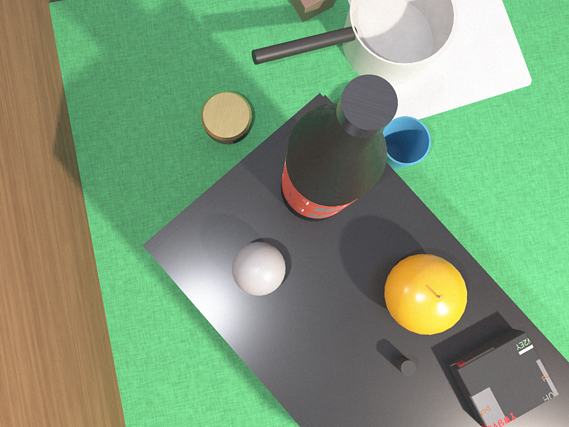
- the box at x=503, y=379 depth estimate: 511 millimeters
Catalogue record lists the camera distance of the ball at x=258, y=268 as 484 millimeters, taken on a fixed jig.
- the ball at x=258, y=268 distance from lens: 484 millimeters
